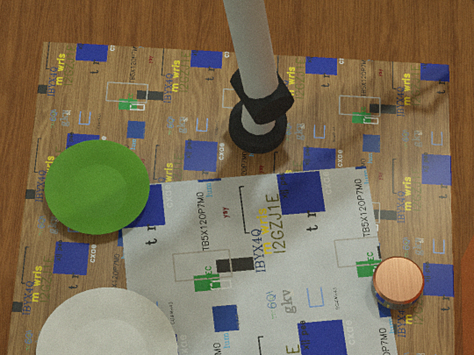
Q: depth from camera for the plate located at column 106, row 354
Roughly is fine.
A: Close to 228 cm.
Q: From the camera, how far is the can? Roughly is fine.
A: About 231 cm.
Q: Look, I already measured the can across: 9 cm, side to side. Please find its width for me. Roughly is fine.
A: It's 9 cm, as stated.
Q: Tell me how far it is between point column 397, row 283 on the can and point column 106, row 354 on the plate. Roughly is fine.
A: 52 cm
